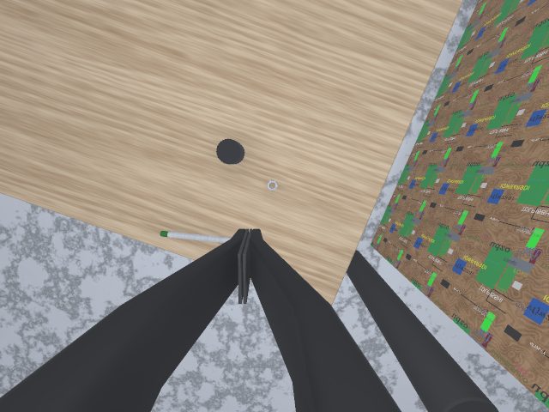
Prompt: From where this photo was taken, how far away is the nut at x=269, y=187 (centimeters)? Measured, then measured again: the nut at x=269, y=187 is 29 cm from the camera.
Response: Depth: 29 cm.

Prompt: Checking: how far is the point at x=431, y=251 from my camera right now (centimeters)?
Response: That's 56.5 cm.

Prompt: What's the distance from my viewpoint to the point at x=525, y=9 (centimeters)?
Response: The camera is 53.9 cm from the point at x=525, y=9.

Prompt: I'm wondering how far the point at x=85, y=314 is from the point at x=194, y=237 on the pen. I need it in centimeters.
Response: 101.1 cm

